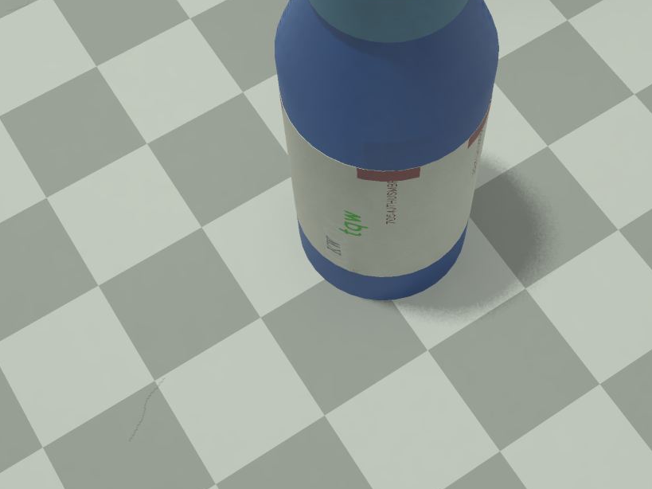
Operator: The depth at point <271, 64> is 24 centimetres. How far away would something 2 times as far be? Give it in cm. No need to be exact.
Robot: 48
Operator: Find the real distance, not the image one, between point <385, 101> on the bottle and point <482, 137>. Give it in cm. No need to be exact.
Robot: 3
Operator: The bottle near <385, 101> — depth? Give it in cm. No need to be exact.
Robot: 15
